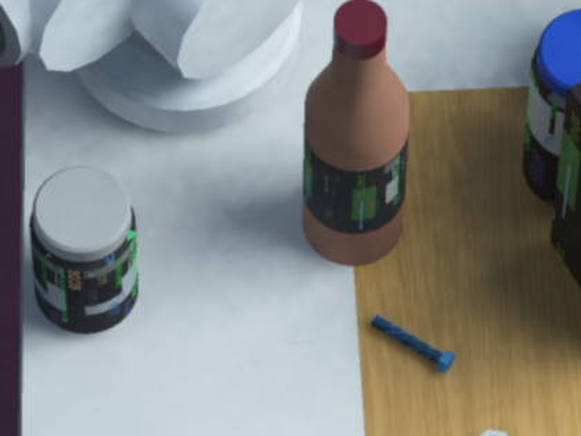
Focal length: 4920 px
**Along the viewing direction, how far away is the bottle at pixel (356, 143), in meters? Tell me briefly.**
Estimated at 2.78 meters.

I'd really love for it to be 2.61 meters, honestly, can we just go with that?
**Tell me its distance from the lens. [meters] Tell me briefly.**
Roughly 2.78 meters from the viewpoint.

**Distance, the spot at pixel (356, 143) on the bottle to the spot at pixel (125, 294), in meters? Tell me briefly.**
Around 0.18 meters.

